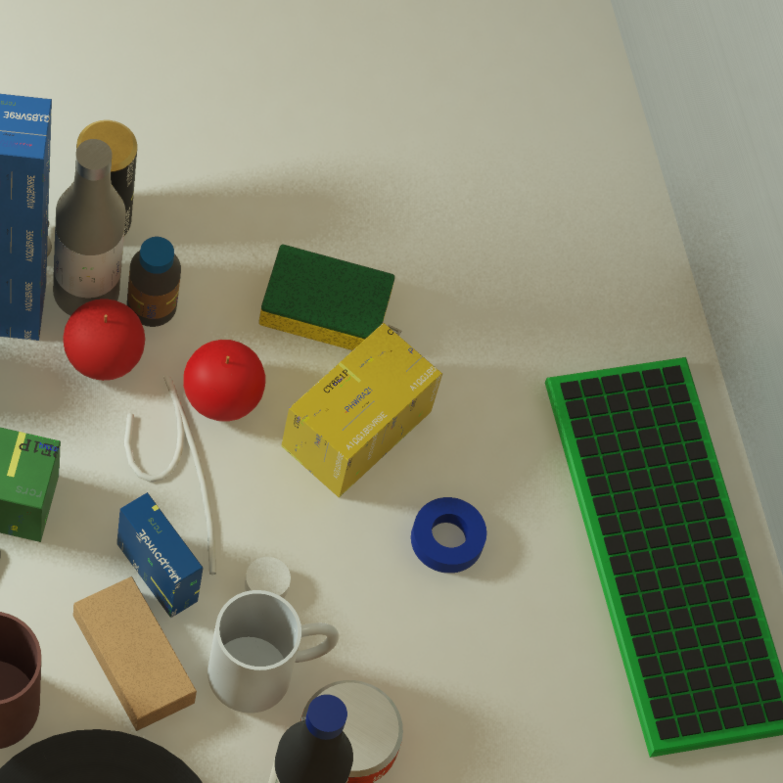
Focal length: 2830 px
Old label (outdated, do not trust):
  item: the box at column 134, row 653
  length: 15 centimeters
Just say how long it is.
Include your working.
Distance ≈ 235.6 cm
Endpoints: (100, 591), (168, 714)
Apparent size = √((168 − 100)² + (714 − 591)²) = 141 px
Real size = distance × apparent size / focal length = 235.6 × 141 / 2830 = 11.7 cm
